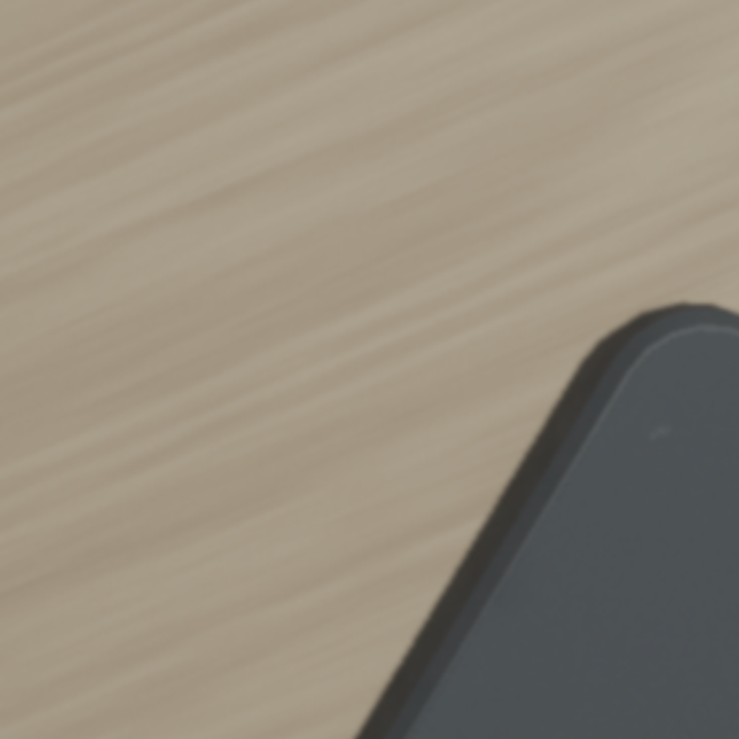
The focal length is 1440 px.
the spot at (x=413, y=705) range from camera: 0.157 metres
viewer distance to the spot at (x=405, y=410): 0.158 metres
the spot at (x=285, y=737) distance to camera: 0.164 metres
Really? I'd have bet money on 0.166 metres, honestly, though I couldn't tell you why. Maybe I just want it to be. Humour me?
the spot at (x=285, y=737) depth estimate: 0.164 metres
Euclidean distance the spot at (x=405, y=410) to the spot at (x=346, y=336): 0.01 metres
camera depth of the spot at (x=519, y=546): 0.153 metres
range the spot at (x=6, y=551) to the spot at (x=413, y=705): 0.047 metres
